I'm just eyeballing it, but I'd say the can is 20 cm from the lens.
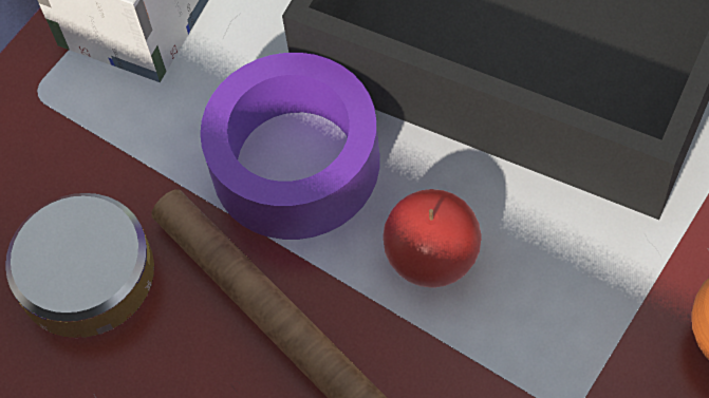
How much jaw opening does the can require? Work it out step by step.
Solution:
Distance ≈ 87.1 cm
Endpoints: (21, 304), (141, 225)
Apparent span = √((141 − 21)² + (304 − 225)²) = 144 px
Focal length ≈ 1450 px
Physical span = distance × apparent span ÷ focal length = 87.1 × 144 ÷ 1450 = 8.6 cm
